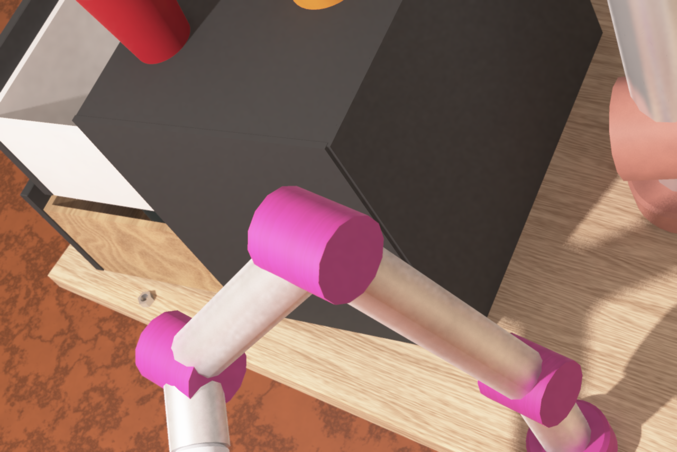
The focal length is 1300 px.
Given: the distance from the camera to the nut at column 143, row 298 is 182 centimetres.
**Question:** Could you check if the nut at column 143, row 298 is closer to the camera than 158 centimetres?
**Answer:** nope

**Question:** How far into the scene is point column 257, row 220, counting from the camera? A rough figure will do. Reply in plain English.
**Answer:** It's 98 centimetres away.

